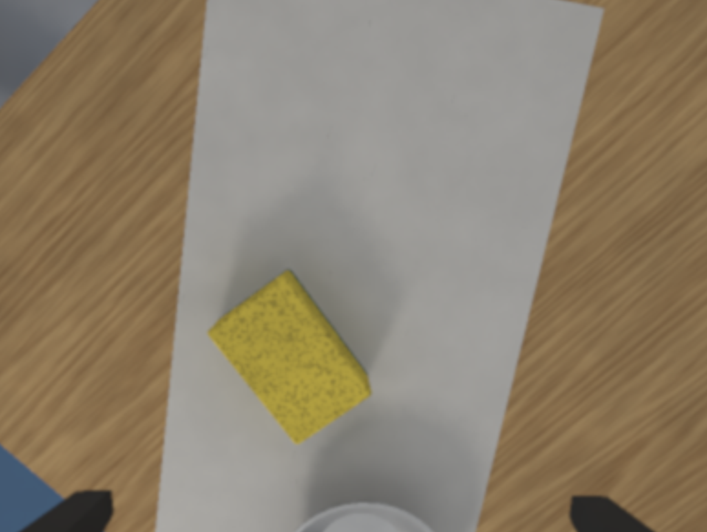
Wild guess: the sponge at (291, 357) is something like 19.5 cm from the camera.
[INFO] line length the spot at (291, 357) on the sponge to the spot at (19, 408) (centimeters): 21.1
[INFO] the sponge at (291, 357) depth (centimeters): 32.3
